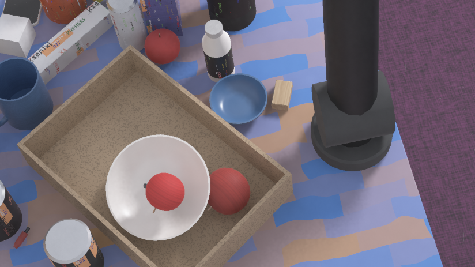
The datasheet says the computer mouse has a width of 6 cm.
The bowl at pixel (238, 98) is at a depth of 173 cm.
